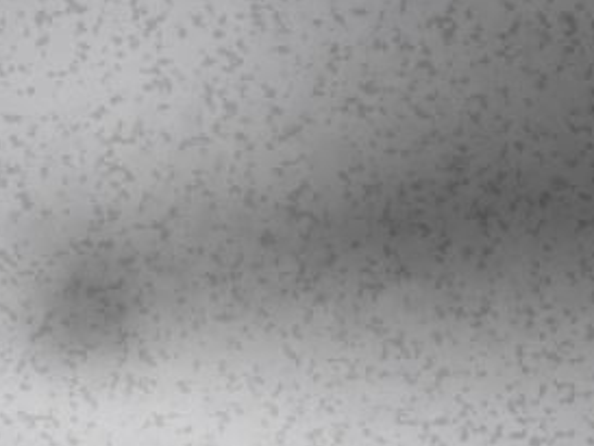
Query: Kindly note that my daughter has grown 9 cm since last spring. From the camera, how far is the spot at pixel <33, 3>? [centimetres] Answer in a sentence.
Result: Its depth is about 17 cm.
